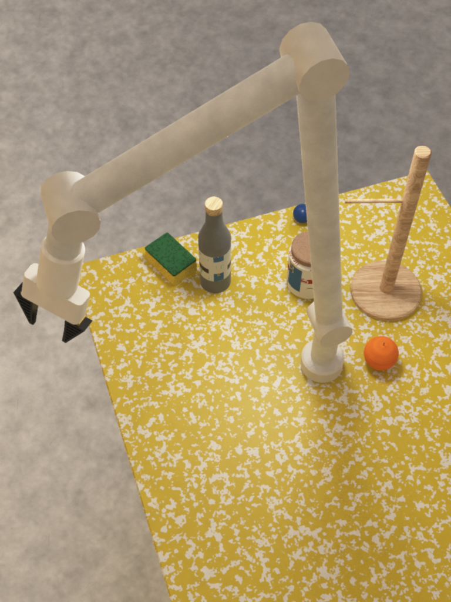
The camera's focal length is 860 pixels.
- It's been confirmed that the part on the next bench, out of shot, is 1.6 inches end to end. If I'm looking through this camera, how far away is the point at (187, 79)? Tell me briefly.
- I'd estimate 118.2 inches.
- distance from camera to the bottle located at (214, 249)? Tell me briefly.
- It's about 60.5 inches away.
